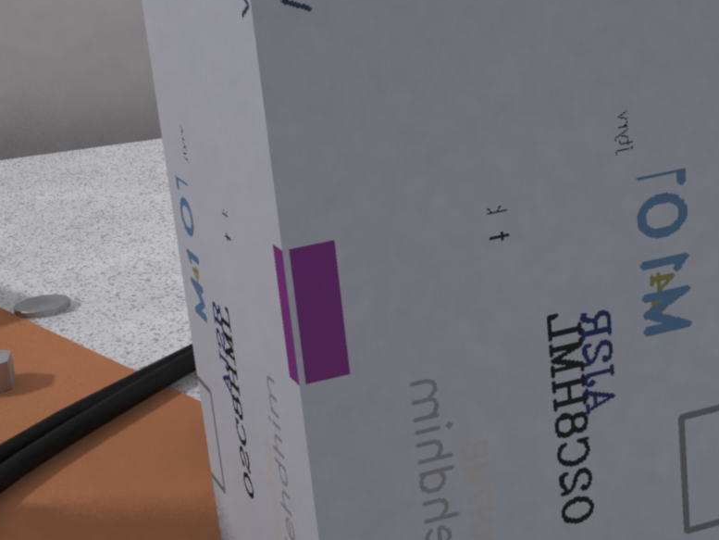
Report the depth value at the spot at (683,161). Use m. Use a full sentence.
The camera sees the spot at (683,161) at a depth of 0.231 metres.
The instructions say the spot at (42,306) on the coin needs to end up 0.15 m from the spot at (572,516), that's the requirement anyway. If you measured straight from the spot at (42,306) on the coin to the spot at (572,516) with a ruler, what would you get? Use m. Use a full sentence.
The distance from the spot at (42,306) on the coin to the spot at (572,516) is 0.298 metres.
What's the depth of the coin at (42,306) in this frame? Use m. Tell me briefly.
The coin at (42,306) is at a depth of 0.502 metres.
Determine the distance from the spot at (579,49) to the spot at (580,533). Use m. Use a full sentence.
The vector from the spot at (579,49) to the spot at (580,533) has a length of 0.074 metres.
